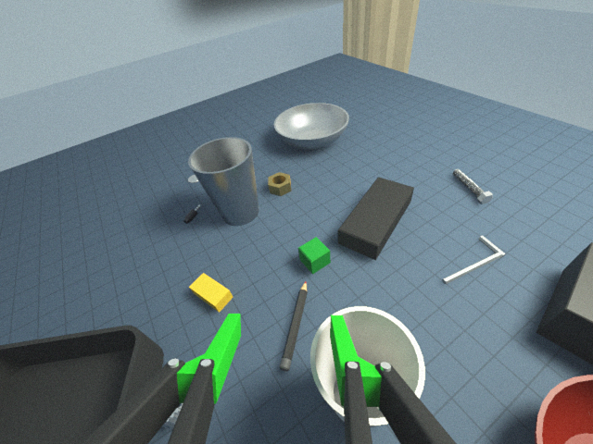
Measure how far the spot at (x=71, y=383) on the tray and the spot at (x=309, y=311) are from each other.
232 millimeters

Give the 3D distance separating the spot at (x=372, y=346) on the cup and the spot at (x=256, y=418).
112 millimeters

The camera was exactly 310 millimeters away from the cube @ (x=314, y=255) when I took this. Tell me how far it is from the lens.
310 millimeters

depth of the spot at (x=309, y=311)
294 millimeters

